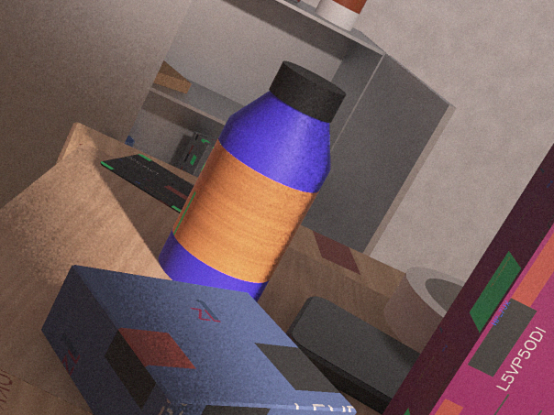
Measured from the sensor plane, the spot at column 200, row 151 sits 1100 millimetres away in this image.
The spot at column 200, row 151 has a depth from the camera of 1100 millimetres.
